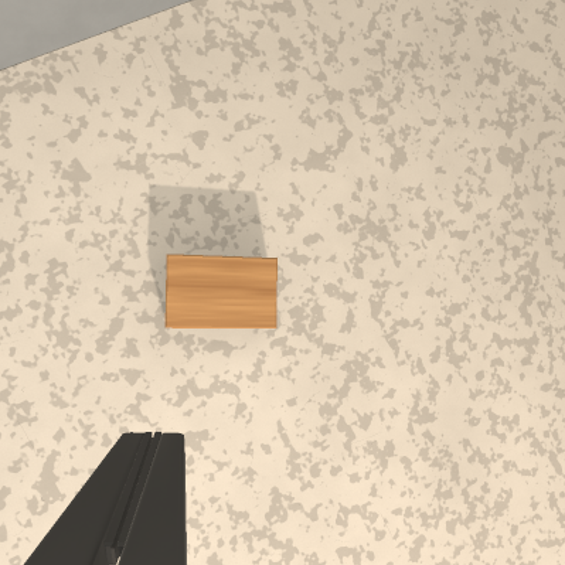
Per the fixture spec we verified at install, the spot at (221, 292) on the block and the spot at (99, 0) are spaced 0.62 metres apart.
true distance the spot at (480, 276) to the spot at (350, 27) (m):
0.16
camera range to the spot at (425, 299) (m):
0.22
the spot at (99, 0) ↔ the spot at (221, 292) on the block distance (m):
0.62
